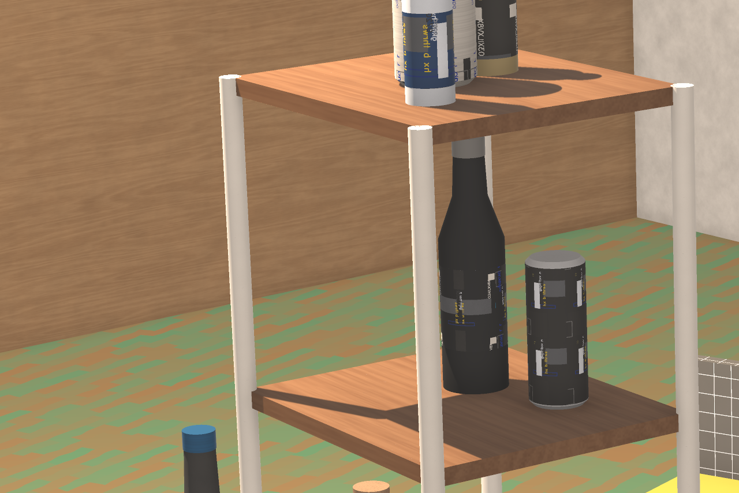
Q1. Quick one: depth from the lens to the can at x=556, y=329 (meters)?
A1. roughly 2.71 metres

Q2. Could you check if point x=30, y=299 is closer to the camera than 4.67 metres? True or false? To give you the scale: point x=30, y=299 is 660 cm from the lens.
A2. false

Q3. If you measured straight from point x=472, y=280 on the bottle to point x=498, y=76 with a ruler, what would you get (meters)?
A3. roughly 0.19 metres

